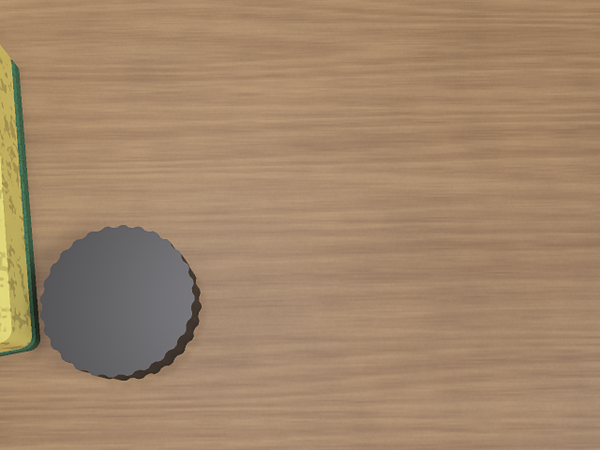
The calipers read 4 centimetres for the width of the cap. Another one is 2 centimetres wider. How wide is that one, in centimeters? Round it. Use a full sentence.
It works out to 6 centimetres.
